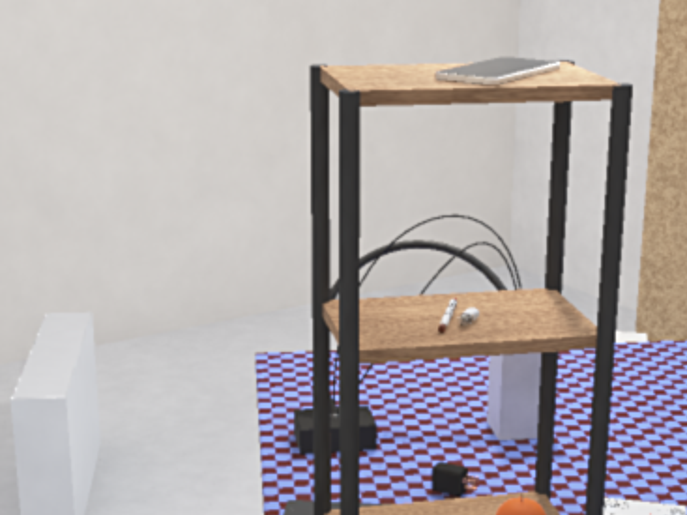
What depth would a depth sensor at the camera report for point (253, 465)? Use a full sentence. Along the camera's viewing axis, point (253, 465) is 12.4 feet out.
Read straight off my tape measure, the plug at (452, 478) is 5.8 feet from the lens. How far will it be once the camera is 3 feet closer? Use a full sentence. It works out to 2.8 feet.
